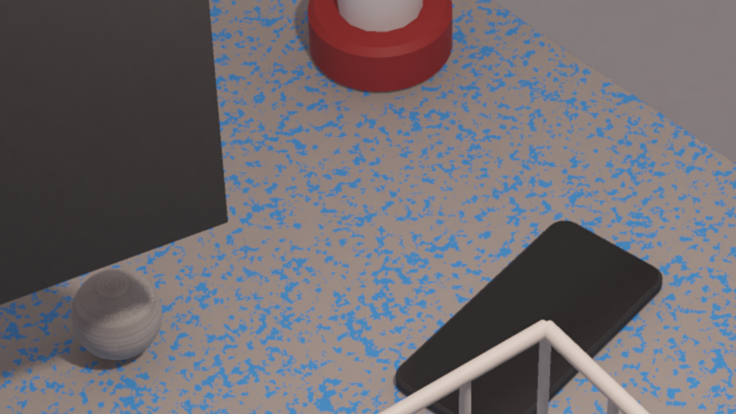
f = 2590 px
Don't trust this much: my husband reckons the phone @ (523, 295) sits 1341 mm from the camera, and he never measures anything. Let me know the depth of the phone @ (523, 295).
Its depth is about 1398 mm.

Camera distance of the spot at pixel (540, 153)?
The spot at pixel (540, 153) sits about 1486 mm away.

